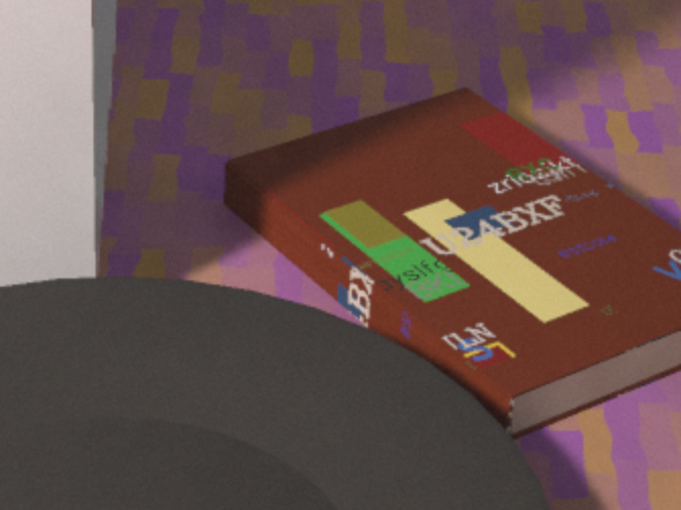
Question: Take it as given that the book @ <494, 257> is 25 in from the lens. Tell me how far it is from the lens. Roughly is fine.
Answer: It's 25 in away.

